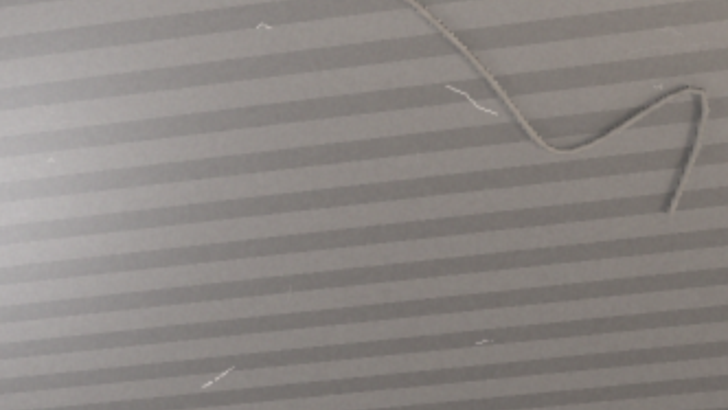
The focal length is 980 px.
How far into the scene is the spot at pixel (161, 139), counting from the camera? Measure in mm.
~409 millimeters

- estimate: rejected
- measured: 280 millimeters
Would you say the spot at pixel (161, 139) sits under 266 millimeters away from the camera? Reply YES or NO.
NO

